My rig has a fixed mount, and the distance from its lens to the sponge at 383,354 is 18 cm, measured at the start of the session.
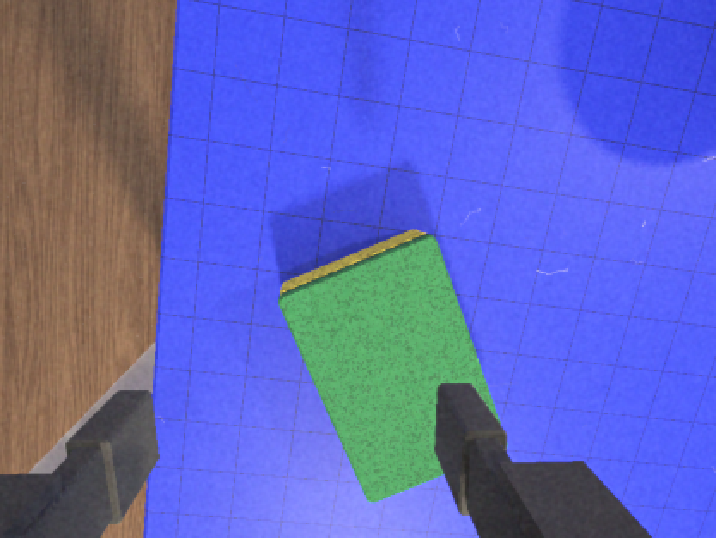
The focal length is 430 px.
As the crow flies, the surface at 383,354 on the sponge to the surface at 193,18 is 15.7 cm.
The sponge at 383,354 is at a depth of 18 cm.
